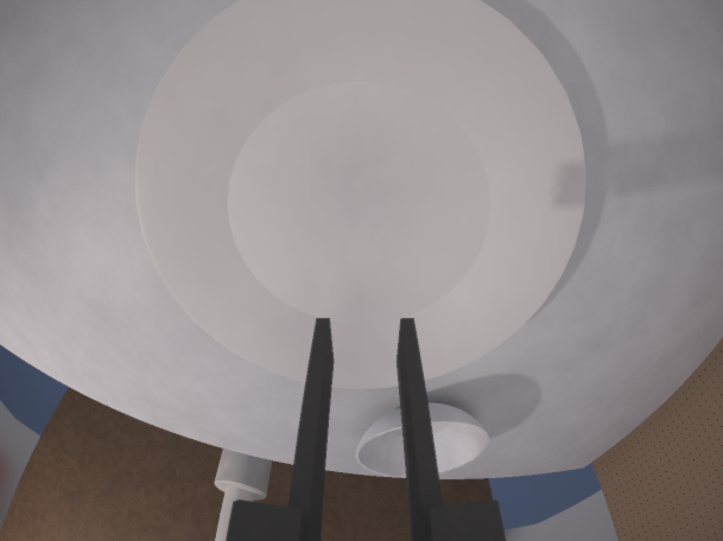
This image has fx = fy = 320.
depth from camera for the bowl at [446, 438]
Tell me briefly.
The bowl at [446, 438] has a depth from the camera of 303 millimeters.
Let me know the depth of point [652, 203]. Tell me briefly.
The distance from the camera to point [652, 203] is 165 millimeters.
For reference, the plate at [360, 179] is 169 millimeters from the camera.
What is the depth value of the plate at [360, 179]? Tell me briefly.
Relative to the camera, the plate at [360, 179] sits at a depth of 169 millimeters.
